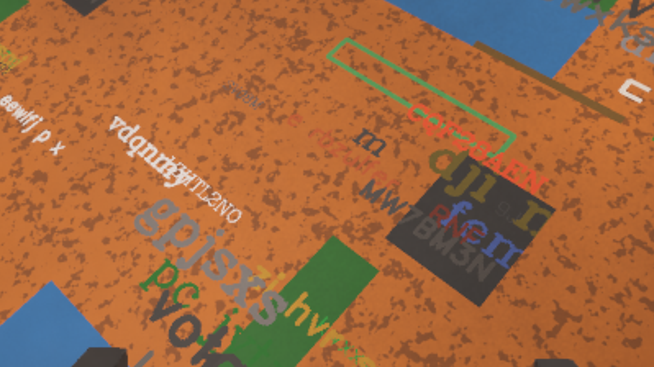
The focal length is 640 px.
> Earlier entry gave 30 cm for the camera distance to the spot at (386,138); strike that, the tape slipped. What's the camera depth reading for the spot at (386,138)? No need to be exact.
27 cm.
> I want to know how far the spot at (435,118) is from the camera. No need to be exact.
28 cm.
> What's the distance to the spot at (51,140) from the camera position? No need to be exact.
30 cm.
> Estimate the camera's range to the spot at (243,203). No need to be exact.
27 cm.
